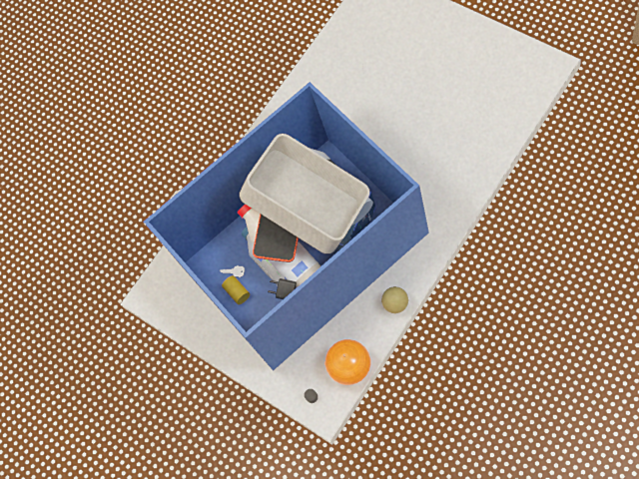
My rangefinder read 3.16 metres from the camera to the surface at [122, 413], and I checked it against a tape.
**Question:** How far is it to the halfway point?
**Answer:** 1.58 metres

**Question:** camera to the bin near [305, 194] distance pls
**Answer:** 2.07 metres

